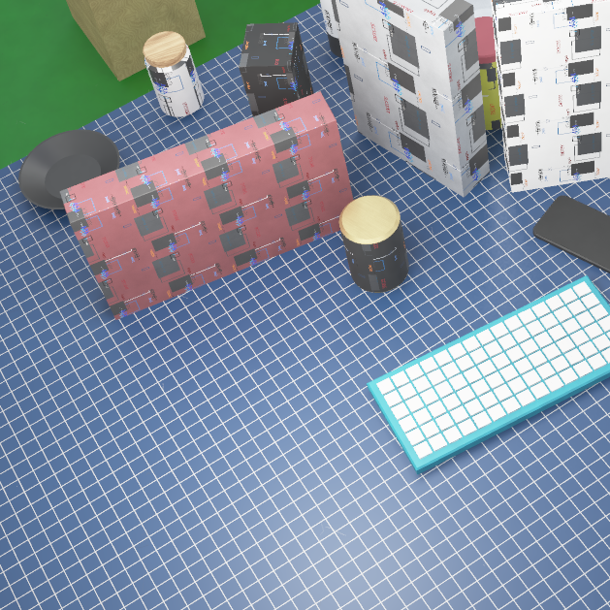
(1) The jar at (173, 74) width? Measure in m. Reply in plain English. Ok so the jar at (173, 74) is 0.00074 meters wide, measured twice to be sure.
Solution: Roughly 0.06 meters. The 0.00074 meters figure must have the wrong number or unit.
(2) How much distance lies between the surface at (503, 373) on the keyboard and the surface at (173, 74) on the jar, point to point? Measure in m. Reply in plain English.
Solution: ~0.62 meters
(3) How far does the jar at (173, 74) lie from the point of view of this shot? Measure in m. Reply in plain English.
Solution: About 1.92 meters.
